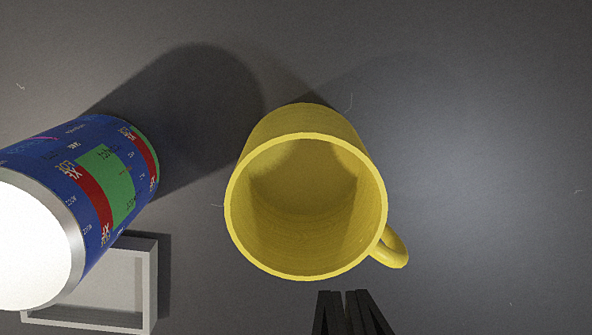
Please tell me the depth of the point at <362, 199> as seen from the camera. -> 24.6 cm.
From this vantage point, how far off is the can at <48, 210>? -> 16.5 cm.
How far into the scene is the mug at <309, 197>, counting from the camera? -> 27.9 cm.
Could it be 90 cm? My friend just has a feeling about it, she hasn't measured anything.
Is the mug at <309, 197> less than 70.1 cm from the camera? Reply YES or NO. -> YES.
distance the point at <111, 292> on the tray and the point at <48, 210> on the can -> 16.7 cm.
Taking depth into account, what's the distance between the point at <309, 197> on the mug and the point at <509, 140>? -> 14.1 cm.
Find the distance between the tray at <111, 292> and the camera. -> 30.7 cm.
